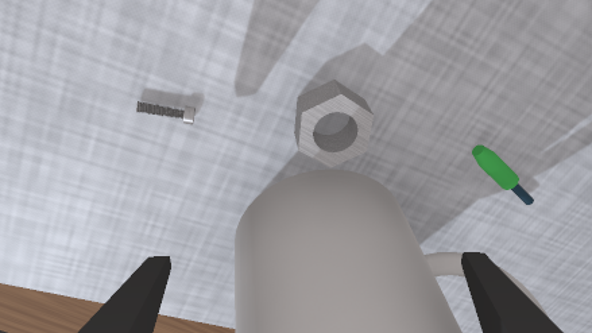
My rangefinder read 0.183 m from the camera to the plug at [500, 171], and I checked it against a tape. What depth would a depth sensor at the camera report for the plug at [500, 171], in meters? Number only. 0.183
